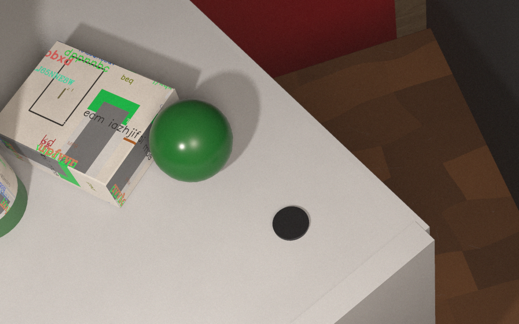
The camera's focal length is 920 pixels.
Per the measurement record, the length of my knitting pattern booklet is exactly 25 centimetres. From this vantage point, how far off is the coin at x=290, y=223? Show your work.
Actual size ≈ 2.0 cm
Edge pixels: (272, 223), (309, 223)
Size in pixels = 309 - 272 = 37 px
Depth = focal length · actual size / size in pixels = 920 · 2.0 / 37 = 49.7 cm
